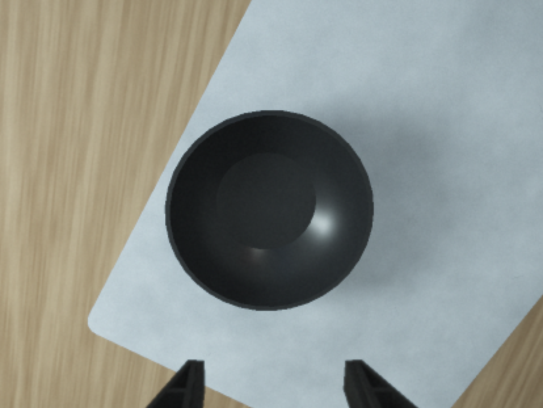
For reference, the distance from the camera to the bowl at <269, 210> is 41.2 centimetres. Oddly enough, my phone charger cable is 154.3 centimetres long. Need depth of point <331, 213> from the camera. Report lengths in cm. 40.7 centimetres
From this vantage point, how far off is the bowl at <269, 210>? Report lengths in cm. 41.2 centimetres
